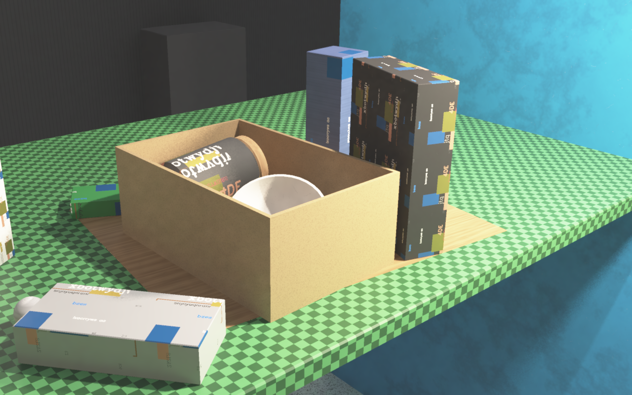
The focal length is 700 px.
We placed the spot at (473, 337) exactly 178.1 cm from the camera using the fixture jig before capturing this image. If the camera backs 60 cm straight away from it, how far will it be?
238.1 cm

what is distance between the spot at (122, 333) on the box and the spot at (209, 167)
30.8 cm

